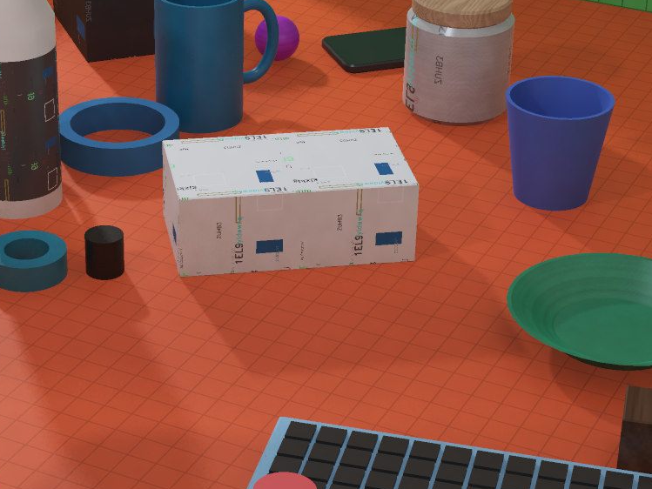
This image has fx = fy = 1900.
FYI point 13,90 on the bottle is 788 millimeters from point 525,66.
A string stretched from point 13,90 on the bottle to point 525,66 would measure 788 millimeters.
